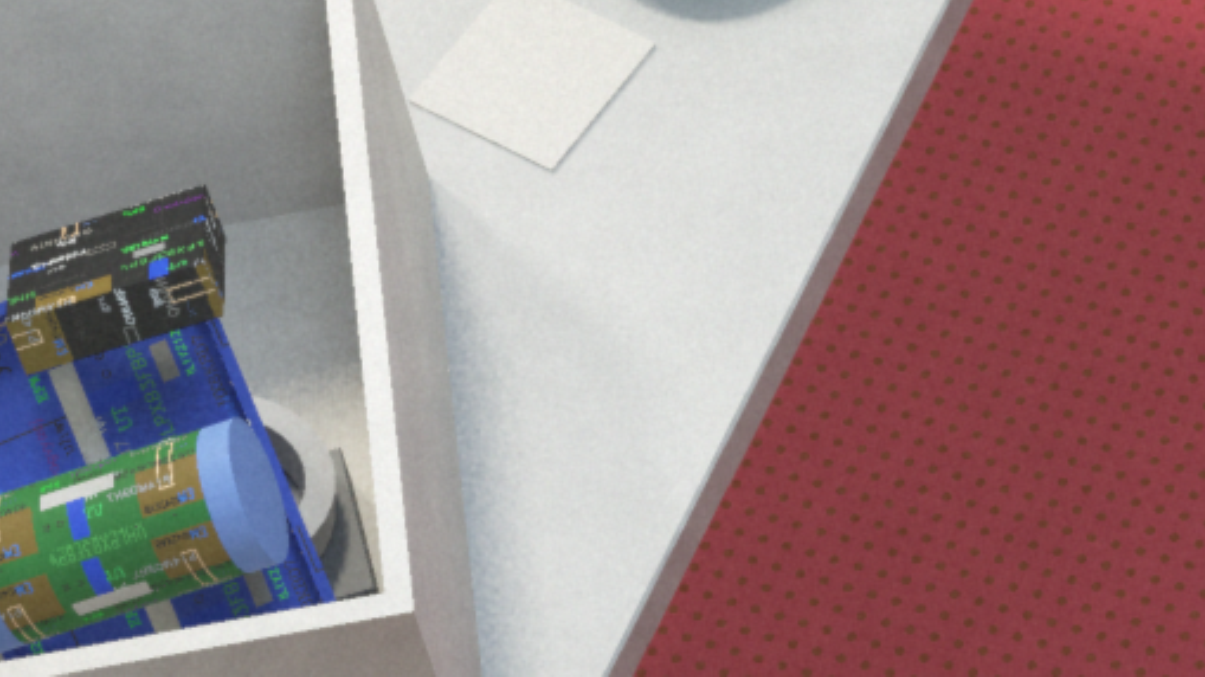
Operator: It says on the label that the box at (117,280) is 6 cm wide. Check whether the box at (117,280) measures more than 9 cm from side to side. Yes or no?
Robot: No.
